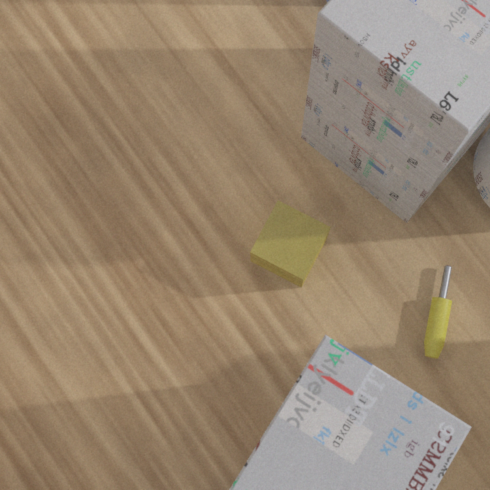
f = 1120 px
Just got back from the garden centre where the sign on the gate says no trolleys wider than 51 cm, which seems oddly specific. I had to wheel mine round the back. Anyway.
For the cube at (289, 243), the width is 3.1 cm.
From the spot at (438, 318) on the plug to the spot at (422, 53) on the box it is 19.3 cm.
